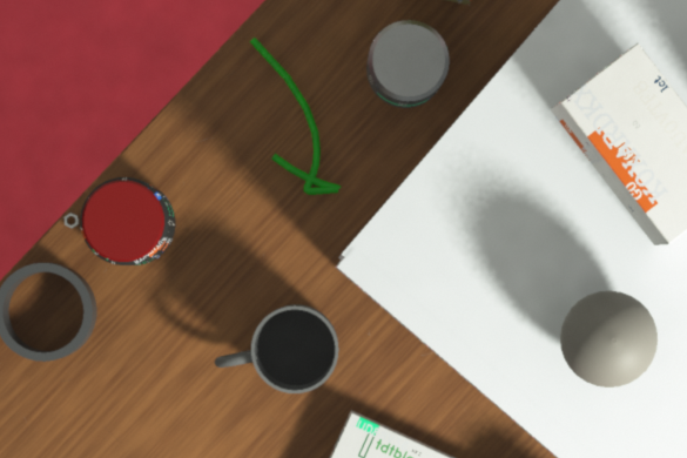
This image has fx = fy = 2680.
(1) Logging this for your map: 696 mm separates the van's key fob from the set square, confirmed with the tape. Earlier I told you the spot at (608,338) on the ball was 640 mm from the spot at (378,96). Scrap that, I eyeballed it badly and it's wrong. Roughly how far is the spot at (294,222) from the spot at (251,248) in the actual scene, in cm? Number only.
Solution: 5
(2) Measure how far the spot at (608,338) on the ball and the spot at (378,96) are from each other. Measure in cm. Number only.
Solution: 78
